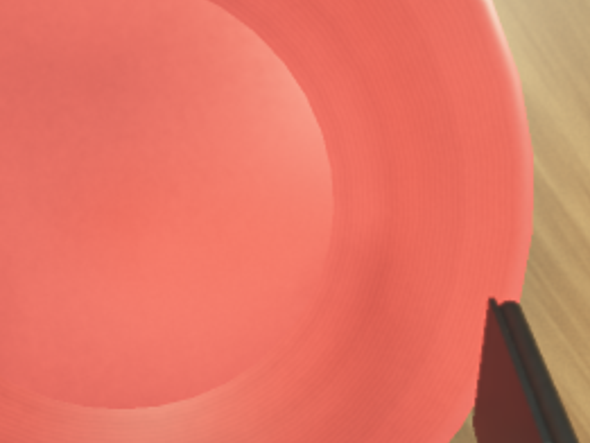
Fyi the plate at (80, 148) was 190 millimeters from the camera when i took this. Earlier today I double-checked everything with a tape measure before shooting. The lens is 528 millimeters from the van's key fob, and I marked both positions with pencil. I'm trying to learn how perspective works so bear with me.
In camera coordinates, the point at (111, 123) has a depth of 189 millimeters.
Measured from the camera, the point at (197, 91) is 188 millimeters away.
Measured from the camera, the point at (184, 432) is 203 millimeters away.
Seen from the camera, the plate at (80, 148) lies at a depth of 190 millimeters.
